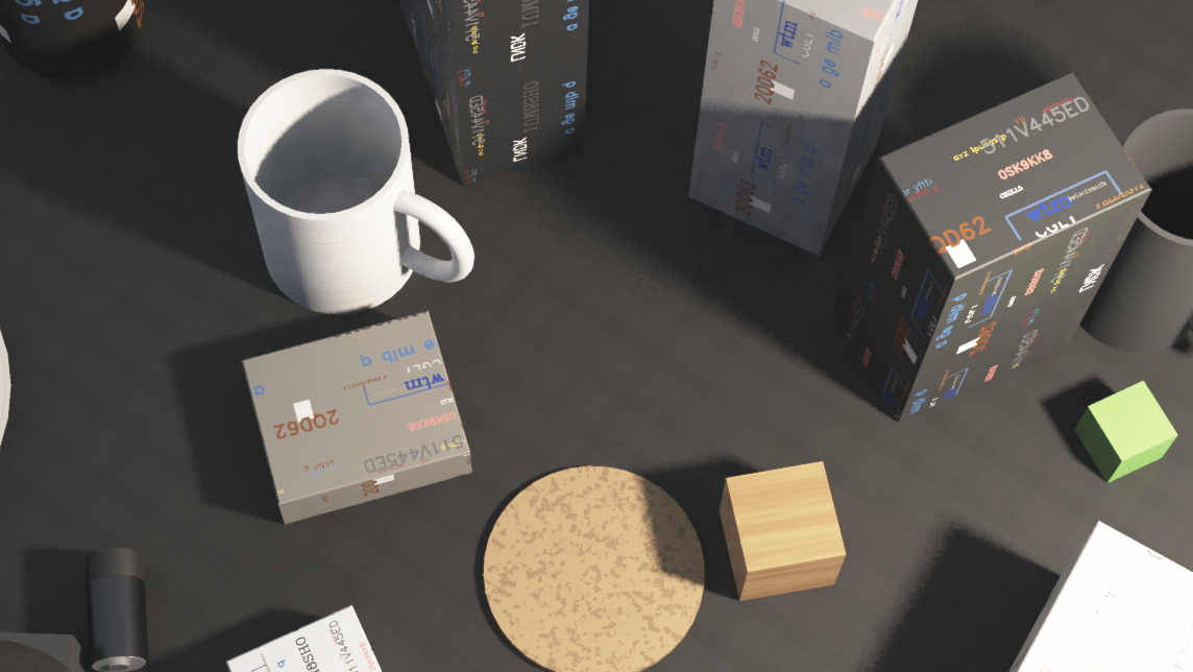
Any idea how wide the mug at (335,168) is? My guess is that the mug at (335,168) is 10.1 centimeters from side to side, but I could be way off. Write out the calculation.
Depth: about 99.8 cm
Opposite edges: (254, 216), (410, 166)
Span in pixels = sqrt((410 - 254)^2 + (216 - 166)^2) = 164 px
Focal length: about 2250 px
Physical span = depth * span in pixels / focal length = 99.8 * 164 / 2250 = 7.3 cm
